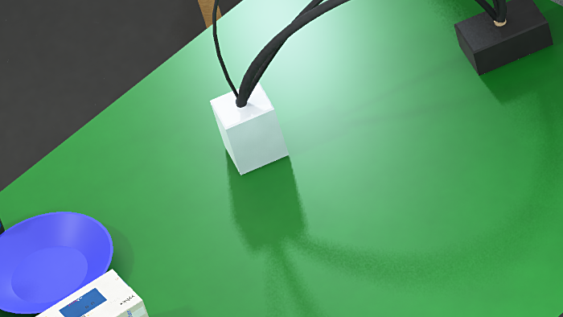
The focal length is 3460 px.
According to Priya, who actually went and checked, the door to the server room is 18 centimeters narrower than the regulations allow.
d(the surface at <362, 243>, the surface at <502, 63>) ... 30 centimeters
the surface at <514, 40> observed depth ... 398 centimeters
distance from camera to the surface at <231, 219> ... 391 centimeters
